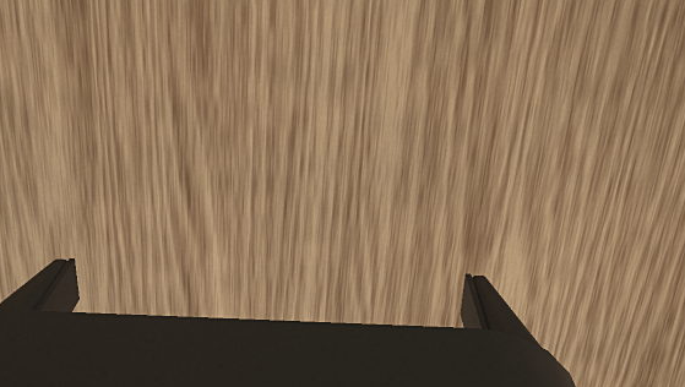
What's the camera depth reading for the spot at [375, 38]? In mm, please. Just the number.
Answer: 179
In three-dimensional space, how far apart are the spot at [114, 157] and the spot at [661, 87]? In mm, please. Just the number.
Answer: 144
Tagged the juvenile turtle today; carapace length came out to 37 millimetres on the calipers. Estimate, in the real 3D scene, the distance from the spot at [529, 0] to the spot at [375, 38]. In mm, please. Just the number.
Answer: 38
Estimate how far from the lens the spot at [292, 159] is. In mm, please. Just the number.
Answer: 194
